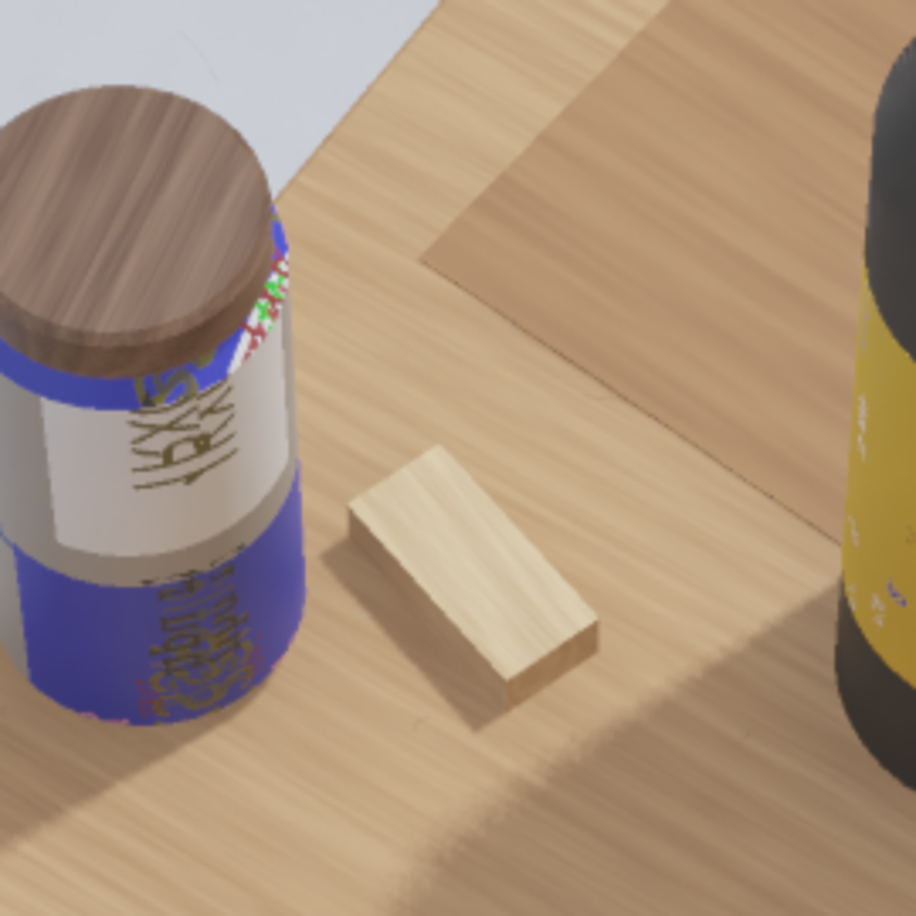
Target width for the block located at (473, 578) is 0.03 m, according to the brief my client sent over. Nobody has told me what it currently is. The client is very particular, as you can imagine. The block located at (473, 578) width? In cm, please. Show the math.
Distance from the camera ≈ 145.4 cm
Endpoints: (426, 619), (521, 533)
Size in pixels = √((521 - 426)² + (619 - 533)²) = 128 px
Focal length ≈ 7090 px
Real size = distance from the camera · size in pixels / focal length = 145.4 · 128 / 7090 = 2.6 cm
